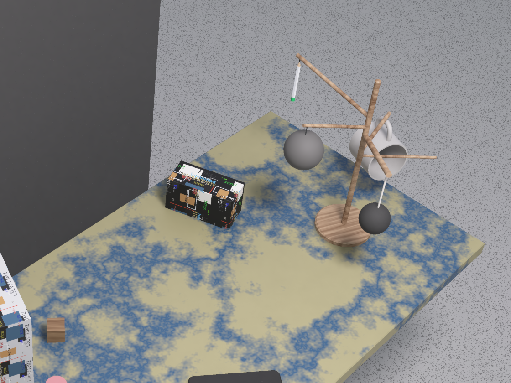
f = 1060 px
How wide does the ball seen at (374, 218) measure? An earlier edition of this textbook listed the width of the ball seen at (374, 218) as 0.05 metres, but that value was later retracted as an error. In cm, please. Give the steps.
Depth ≈ 186.5 cm
Edges: (358, 218), (390, 218)
Size in the image = 390 − 358 = 32 px
Physical size = depth × size in the image ÷ focal length = 186.5 × 32 ÷ 1060 = 5.6 cm
